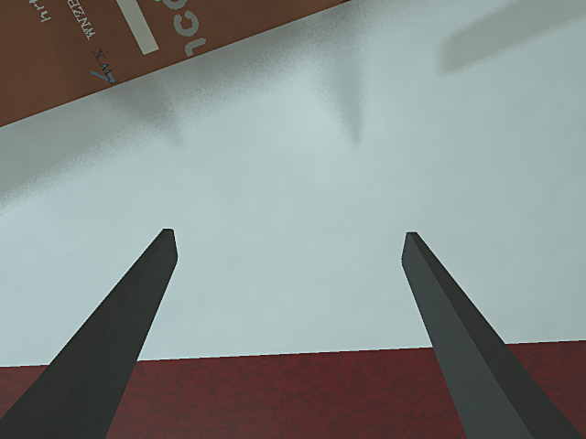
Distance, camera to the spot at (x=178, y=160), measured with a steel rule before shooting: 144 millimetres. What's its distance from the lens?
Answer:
144 millimetres
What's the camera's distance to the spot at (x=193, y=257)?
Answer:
170 millimetres
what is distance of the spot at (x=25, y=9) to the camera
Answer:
106 millimetres
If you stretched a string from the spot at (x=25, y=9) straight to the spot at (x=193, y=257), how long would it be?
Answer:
105 millimetres
